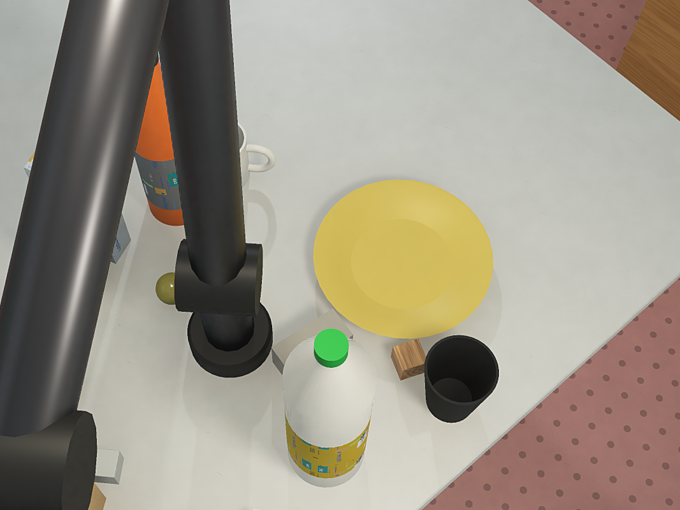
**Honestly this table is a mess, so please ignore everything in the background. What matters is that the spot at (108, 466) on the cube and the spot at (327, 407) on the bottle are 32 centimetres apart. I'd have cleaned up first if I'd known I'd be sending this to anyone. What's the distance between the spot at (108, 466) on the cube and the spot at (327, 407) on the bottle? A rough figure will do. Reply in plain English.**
32 centimetres, going by the figure you gave.

